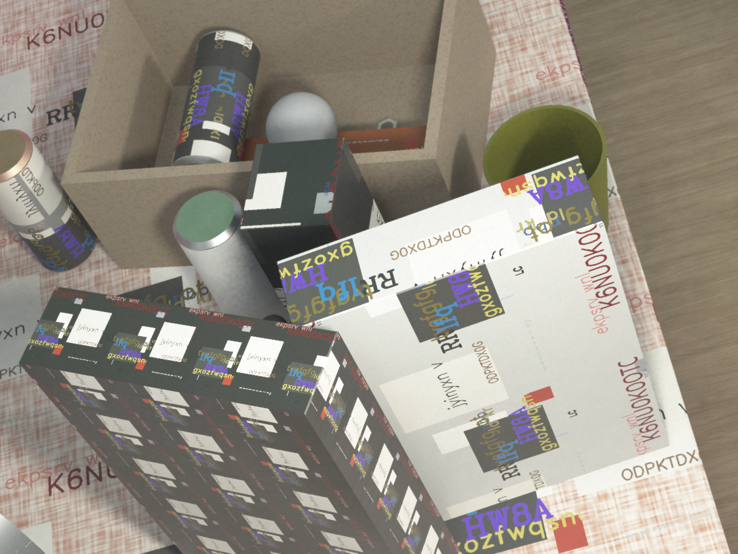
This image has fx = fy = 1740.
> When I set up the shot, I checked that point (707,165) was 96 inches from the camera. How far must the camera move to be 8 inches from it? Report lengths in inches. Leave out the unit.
88
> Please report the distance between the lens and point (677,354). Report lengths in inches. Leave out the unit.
90
